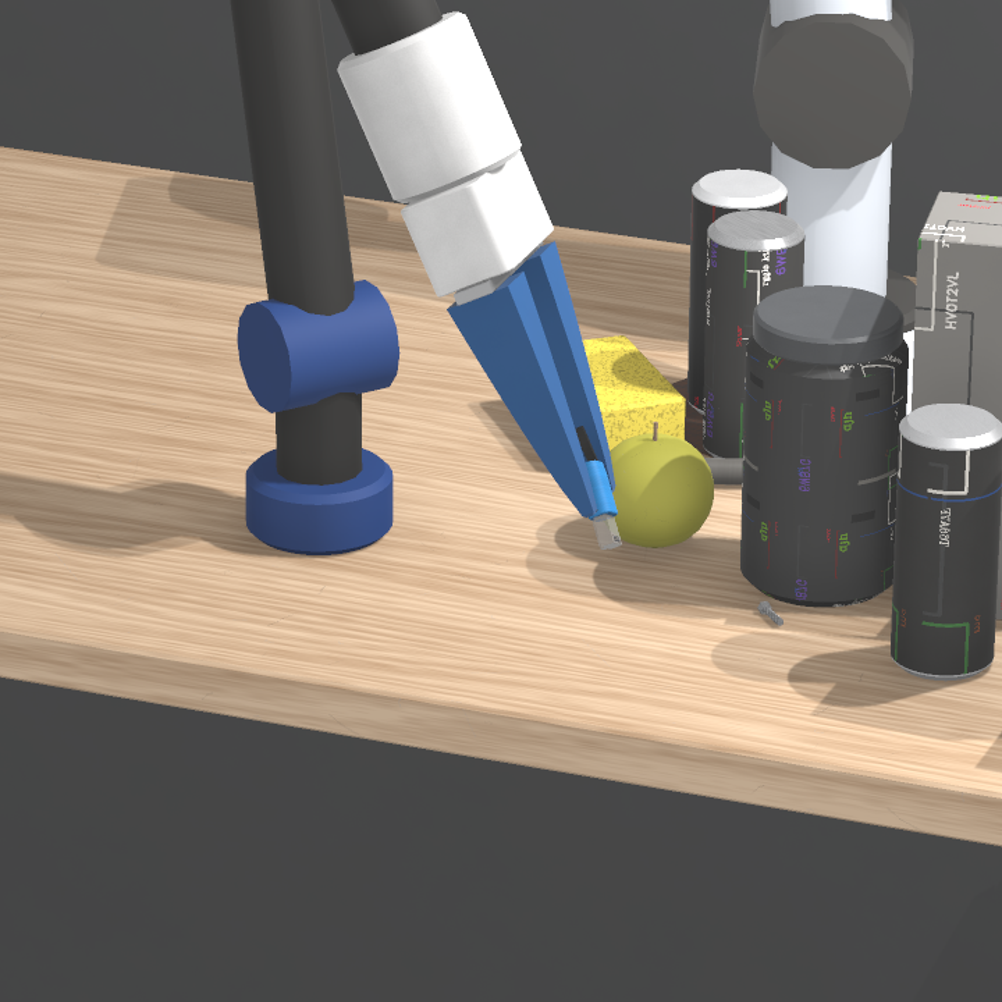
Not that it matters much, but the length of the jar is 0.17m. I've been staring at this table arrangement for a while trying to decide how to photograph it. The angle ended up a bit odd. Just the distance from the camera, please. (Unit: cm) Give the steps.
Physical span = 17.0 cm (as stated)
Endpoints: (820, 607), (829, 286)
Span in pixels = √((829 − 820)² + (607 − 286)²) = 321 px
Focal length ≈ 5480 px
Distance from the camera = focal length × physical span / span in pixels = 5480 × 17.0 / 321 = 290.2 cm
